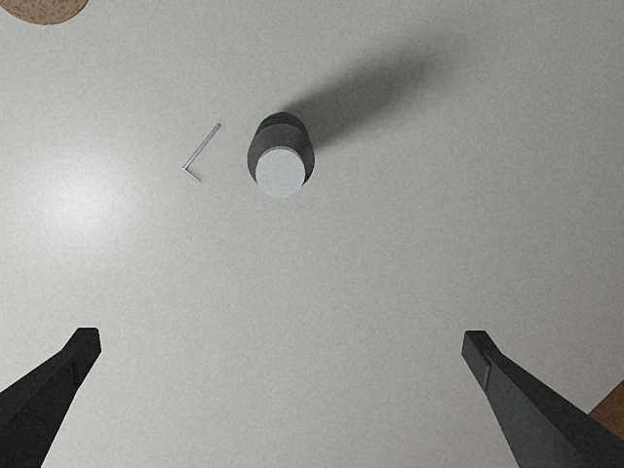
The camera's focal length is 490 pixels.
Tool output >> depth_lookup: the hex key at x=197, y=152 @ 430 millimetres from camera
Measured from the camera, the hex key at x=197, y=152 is 430 millimetres away.
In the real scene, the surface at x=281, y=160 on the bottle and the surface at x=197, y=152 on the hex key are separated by 164 millimetres, point to point.
